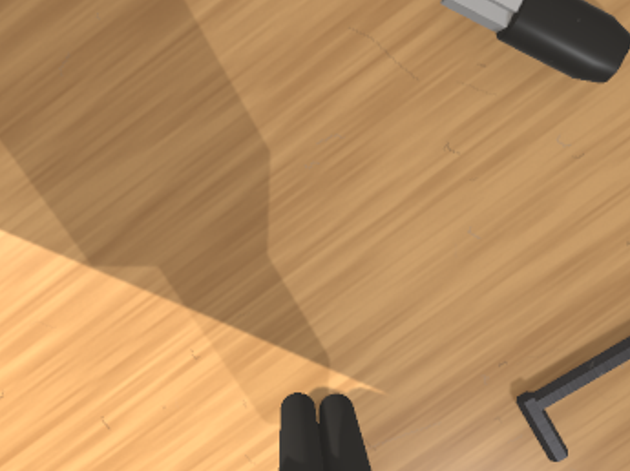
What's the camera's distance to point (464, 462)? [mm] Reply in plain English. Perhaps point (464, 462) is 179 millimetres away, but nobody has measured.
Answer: It's roughly 180 millimetres from the lens.
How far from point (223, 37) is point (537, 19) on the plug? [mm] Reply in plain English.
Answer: The distance is about 70 millimetres.
